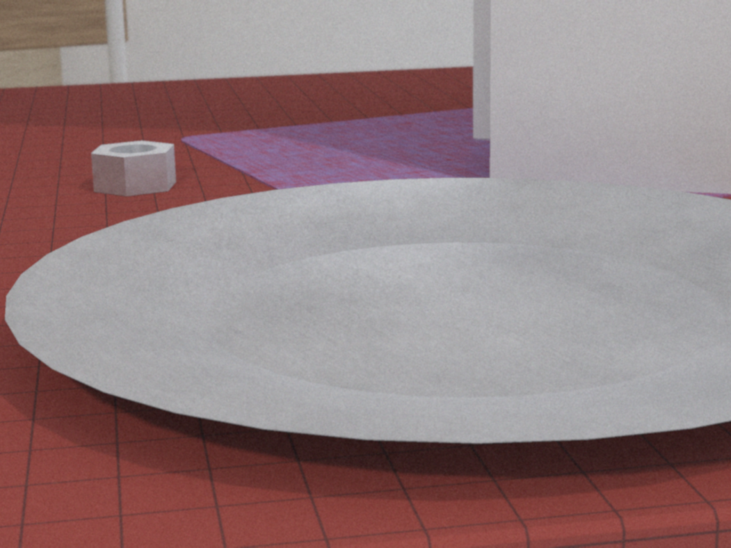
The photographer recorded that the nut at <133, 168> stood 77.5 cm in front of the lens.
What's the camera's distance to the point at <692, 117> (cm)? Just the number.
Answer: 74.4
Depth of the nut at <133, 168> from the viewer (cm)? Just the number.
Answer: 77.5
